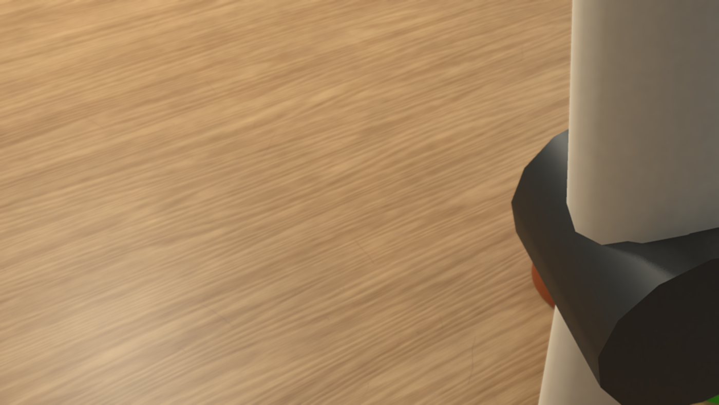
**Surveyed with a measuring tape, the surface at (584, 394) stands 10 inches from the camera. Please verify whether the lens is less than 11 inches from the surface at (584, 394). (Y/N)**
Y

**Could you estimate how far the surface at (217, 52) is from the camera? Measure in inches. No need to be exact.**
27

